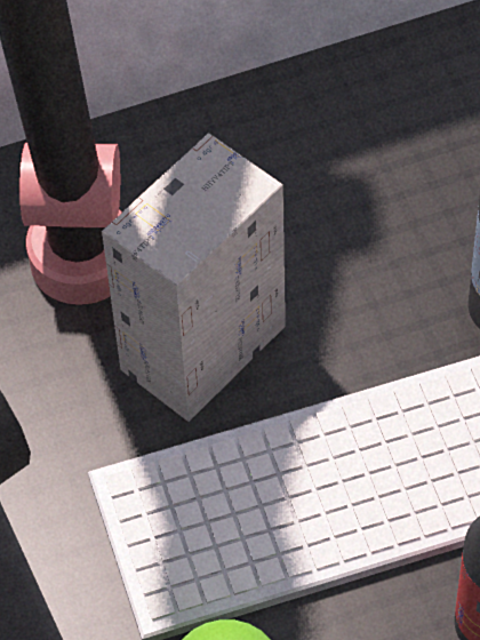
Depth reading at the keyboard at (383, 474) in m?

1.53 meters

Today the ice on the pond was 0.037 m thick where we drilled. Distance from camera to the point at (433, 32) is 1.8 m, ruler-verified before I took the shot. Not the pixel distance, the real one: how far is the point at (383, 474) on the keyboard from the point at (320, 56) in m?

0.39 meters

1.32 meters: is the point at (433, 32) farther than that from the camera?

Yep

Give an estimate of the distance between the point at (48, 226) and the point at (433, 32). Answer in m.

0.38 meters

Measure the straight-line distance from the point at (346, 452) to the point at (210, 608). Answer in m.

0.15 meters

